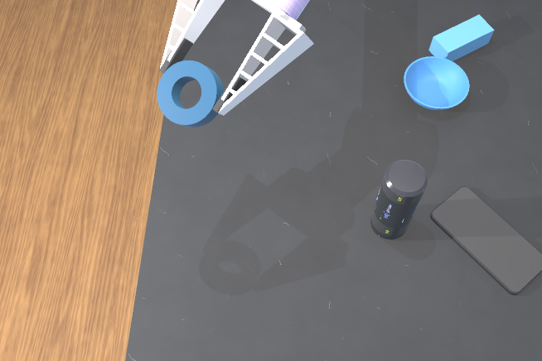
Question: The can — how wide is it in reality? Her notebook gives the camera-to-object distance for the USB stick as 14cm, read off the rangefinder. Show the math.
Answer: Depth ≈ 79.4 cm
Edge pixels: (379, 193), (417, 206)
Size in the image = sqrt((417 - 379)^2 + (206 - 193)^2) = 40 px
Focal length ≈ 630 px
True size = depth * size in the image / focal length = 79.4 * 40 / 630 = 5.0 cm
